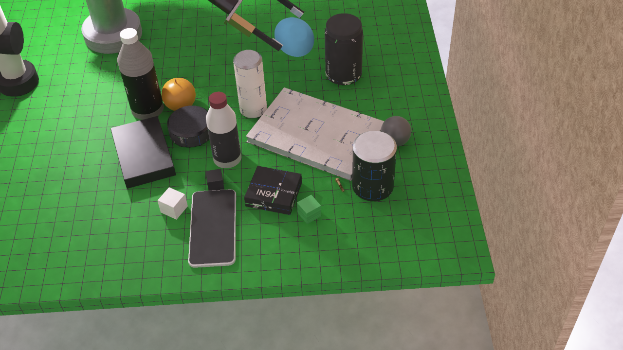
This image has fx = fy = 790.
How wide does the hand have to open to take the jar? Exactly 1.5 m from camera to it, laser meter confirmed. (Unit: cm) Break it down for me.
Distance ≈ 150.0 cm, as given
Edge pixels: (325, 49), (362, 49)
Span in the image = 362 - 325 = 37 px
Physical span = distance * span in the image / focal length = 150.0 * 37 / 790 = 7.0 cm
